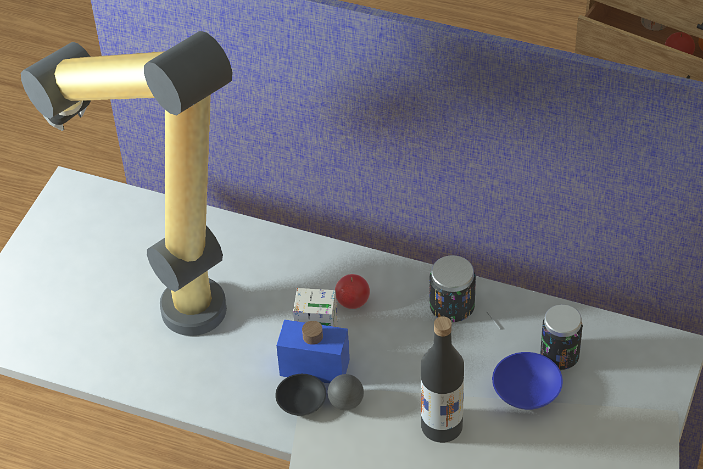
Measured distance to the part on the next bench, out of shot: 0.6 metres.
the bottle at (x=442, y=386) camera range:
2.96 metres
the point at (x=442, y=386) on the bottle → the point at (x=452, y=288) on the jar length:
0.29 metres
